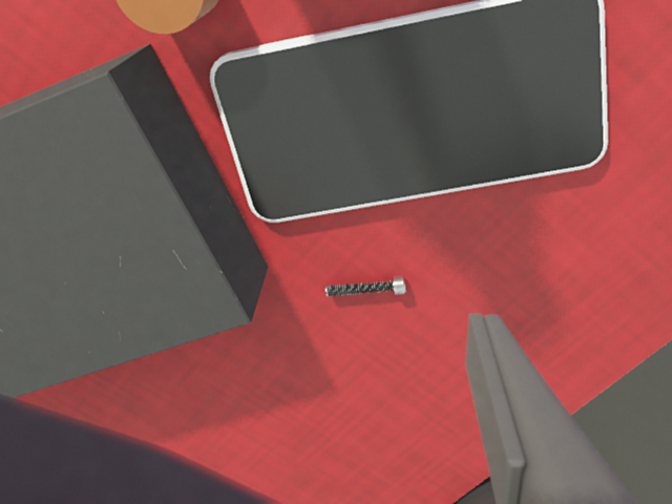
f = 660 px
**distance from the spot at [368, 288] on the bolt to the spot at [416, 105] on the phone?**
approx. 3.6 in

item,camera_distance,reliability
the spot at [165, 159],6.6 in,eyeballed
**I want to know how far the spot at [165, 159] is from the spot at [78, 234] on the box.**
approx. 1.9 in

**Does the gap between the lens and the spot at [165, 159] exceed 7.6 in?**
yep

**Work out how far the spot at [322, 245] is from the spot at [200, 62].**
approx. 3.8 in

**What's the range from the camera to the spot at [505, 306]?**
approx. 12.7 in

